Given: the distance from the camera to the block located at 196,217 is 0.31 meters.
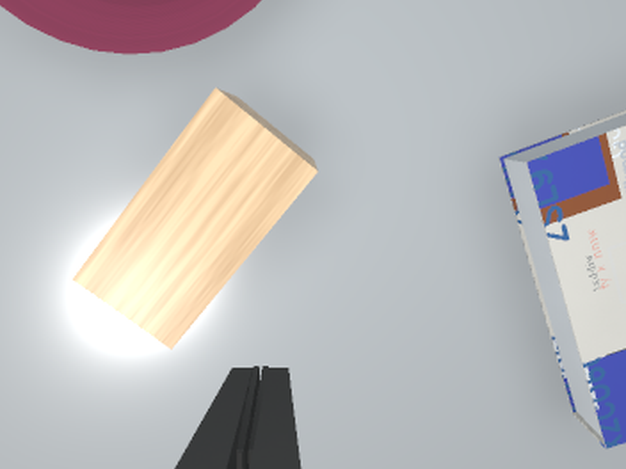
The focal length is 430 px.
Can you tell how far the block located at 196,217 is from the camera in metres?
0.31 meters
